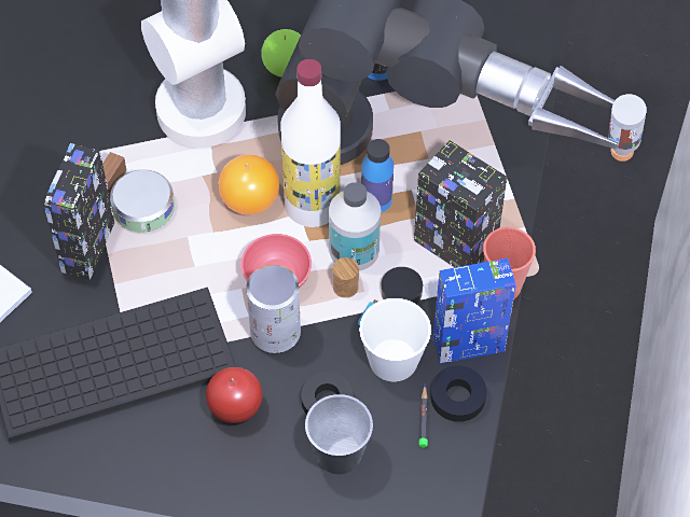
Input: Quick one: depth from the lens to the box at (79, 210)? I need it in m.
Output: The camera is 2.19 m from the box at (79, 210).
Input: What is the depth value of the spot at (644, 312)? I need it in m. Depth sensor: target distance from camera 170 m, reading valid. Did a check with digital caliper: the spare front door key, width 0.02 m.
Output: Roughly 3.16 m. The 170 m figure must have the wrong number or unit.
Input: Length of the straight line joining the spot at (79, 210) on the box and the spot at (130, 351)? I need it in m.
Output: Straight line: 0.2 m.
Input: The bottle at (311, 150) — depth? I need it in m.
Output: 2.2 m, roughly.
